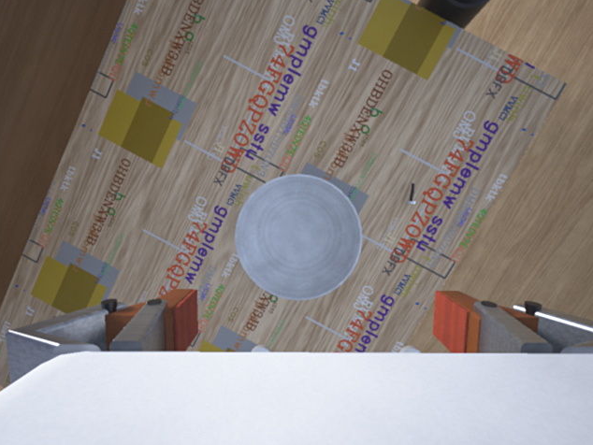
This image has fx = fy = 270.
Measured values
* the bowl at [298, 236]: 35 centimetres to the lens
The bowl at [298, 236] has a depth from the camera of 35 centimetres.
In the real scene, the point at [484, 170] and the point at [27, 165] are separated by 65 centimetres, point to point.
